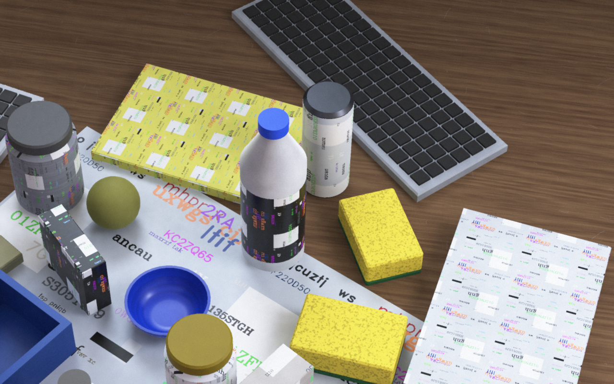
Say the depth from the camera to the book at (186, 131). 1.63 metres.
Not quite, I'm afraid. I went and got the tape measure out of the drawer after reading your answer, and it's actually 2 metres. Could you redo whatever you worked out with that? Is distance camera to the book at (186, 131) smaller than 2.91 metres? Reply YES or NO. YES.
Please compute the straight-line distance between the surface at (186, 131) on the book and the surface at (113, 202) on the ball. 0.19 metres.
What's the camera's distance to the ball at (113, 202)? 1.86 metres.
